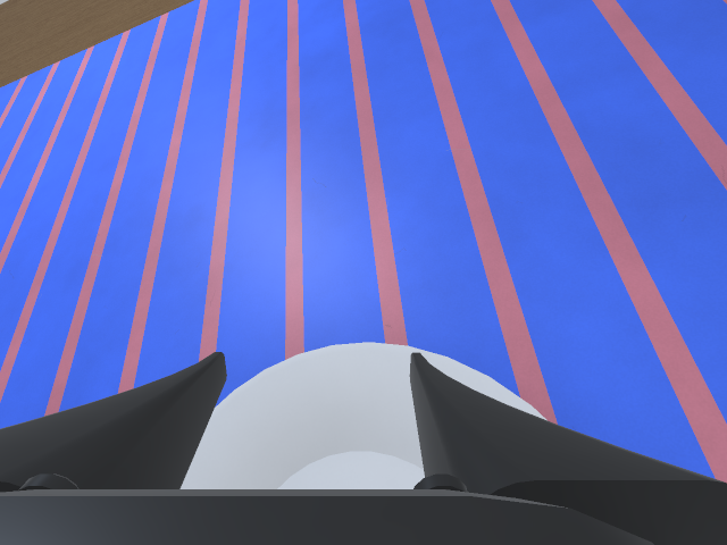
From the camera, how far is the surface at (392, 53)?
0.239 m
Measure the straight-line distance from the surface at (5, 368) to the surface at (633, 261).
0.321 m
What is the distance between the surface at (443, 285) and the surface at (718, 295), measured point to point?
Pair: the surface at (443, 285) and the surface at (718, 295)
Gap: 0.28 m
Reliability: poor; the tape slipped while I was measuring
0.091 m
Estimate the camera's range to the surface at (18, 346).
0.225 m
